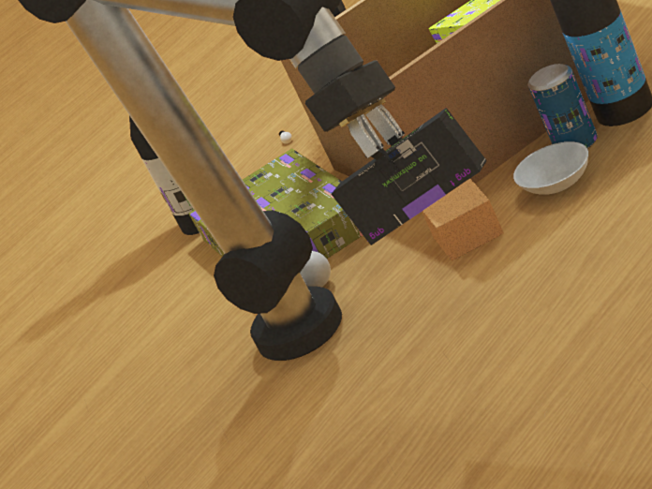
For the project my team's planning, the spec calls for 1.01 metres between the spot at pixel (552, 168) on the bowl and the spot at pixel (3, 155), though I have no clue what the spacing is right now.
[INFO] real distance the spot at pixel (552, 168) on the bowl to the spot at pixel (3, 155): 1.37 metres.
